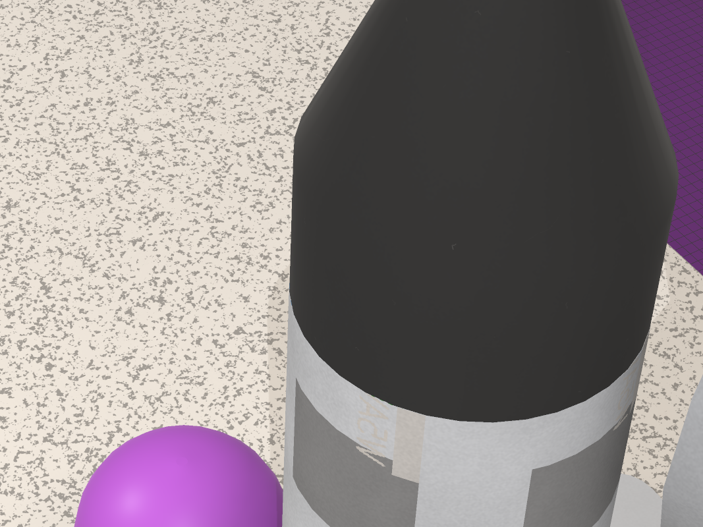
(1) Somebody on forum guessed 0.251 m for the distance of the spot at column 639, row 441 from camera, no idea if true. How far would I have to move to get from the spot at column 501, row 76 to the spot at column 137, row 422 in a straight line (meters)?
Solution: 0.266
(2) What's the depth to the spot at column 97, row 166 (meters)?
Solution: 0.671
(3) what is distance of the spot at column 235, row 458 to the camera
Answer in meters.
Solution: 0.505
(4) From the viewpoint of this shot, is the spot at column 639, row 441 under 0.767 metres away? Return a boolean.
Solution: True
